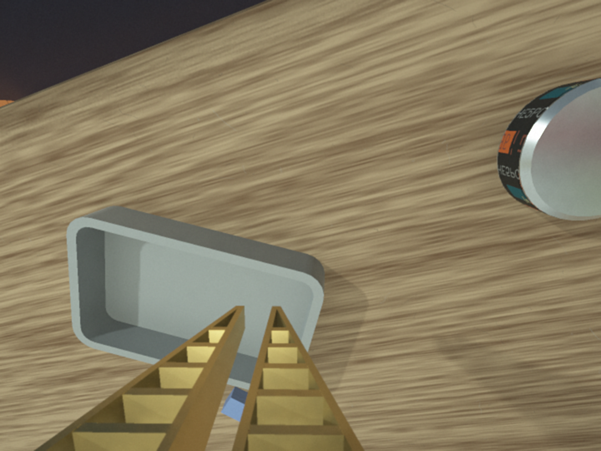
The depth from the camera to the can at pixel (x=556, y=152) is 7 in.
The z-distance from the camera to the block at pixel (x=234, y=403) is 12 in.
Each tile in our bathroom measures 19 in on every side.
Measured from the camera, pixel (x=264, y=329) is 11 in away.
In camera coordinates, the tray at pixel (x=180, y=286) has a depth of 11 in.
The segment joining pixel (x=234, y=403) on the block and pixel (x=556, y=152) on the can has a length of 14 in.
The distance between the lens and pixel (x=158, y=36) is 35 in.
